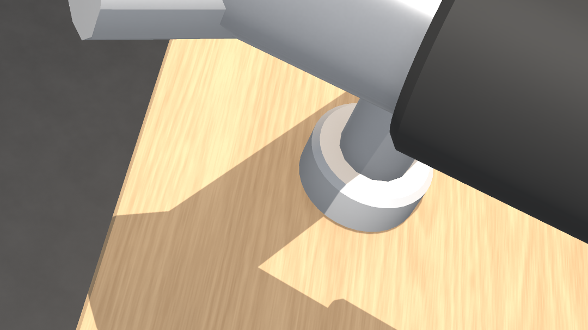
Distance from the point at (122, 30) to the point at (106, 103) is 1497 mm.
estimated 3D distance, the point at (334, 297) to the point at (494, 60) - 366 mm
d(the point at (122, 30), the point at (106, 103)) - 1497 mm
